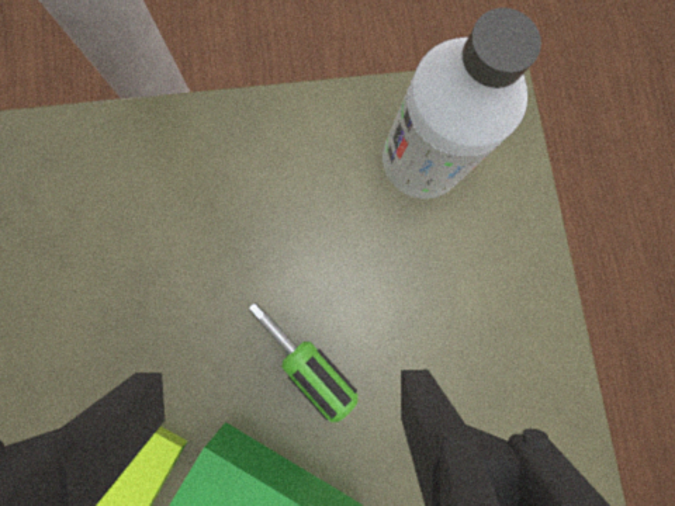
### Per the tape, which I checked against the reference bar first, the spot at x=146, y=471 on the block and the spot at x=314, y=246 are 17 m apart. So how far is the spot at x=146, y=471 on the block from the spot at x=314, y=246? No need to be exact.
I think there's been a mix-up: it looks like 17 cm, not 17 m.

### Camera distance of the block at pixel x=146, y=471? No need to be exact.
27 cm

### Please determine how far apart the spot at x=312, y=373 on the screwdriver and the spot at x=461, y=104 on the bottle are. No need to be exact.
17 cm

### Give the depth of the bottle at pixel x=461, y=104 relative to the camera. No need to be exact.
21 cm

